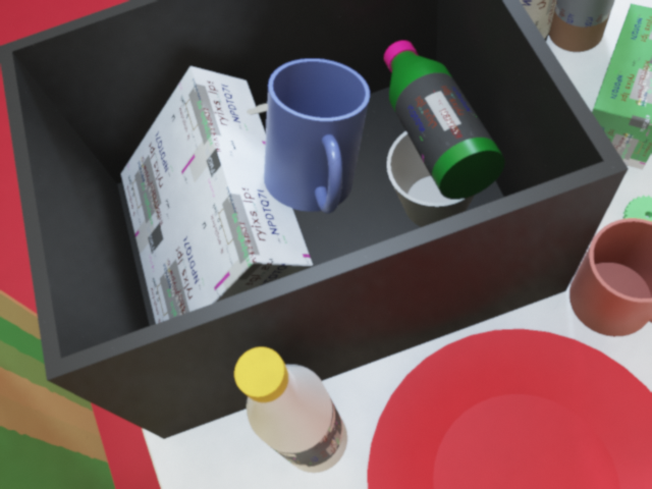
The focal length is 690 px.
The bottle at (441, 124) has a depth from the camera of 22.6 inches.
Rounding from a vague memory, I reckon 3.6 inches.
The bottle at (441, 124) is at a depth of 22.6 inches.
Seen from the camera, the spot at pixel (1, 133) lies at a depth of 64 inches.
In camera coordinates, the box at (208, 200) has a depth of 22.8 inches.
